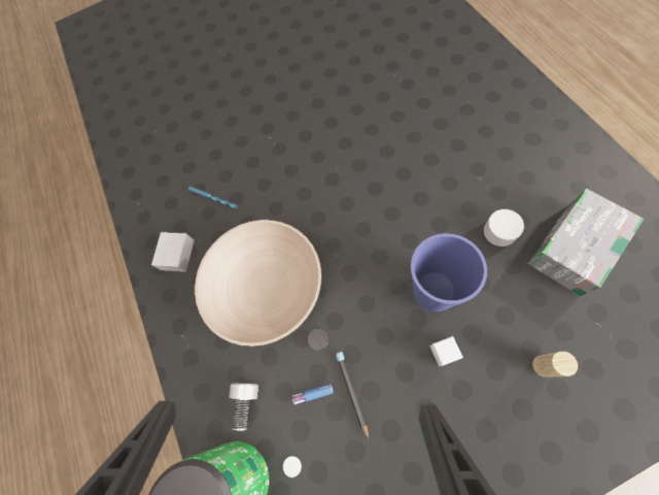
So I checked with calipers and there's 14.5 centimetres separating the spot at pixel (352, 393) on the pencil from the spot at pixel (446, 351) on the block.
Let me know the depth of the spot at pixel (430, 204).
Depth: 61.4 centimetres.
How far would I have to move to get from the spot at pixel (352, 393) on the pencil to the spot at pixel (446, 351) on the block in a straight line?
I get 14.5 centimetres.
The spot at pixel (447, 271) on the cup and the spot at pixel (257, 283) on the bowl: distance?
Straight line: 30.2 centimetres.
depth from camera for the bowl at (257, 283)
59.6 centimetres from the camera.
